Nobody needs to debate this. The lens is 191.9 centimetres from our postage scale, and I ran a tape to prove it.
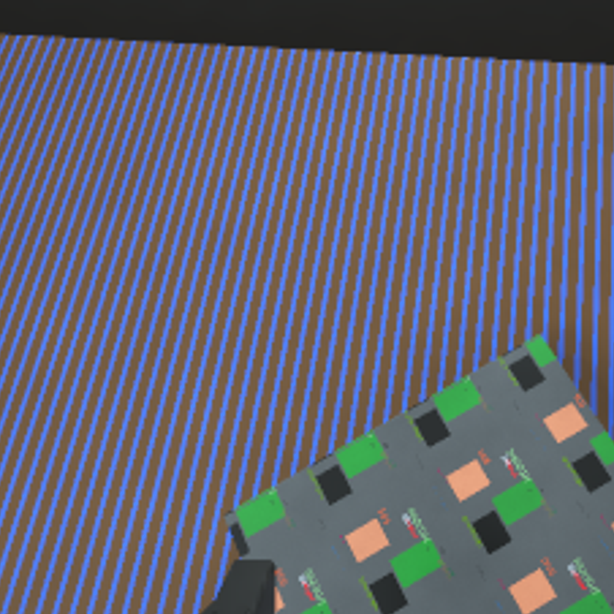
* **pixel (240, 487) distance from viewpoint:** 34 centimetres
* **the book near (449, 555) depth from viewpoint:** 27.7 centimetres
